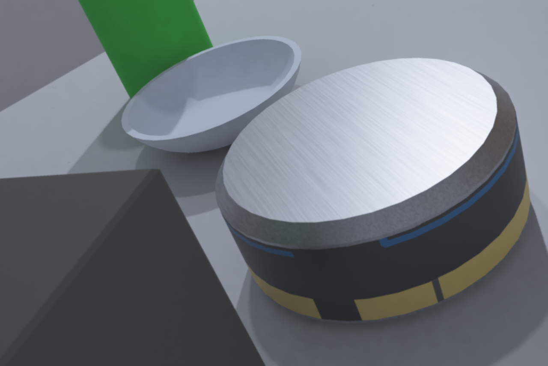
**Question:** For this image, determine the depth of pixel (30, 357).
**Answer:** 88 mm

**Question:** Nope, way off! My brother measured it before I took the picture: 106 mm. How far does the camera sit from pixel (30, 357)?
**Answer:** 106 mm

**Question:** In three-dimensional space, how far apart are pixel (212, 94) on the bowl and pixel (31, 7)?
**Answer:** 3250 mm

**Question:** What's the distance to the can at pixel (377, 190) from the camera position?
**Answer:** 193 mm

